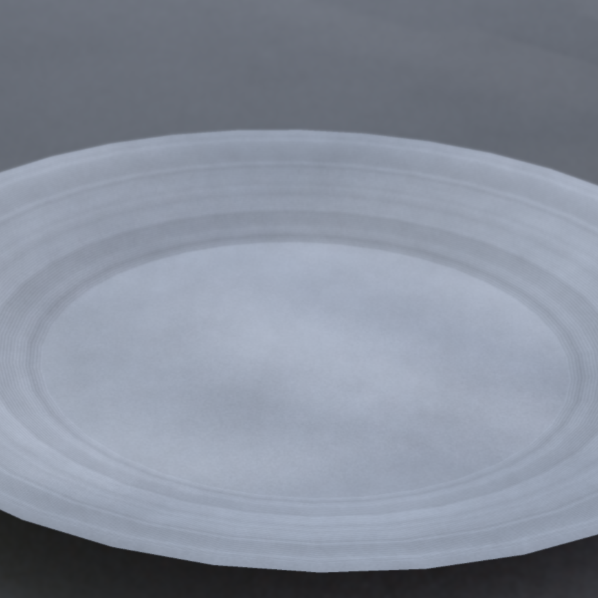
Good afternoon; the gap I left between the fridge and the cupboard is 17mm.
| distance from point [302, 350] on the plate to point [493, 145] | 184mm |
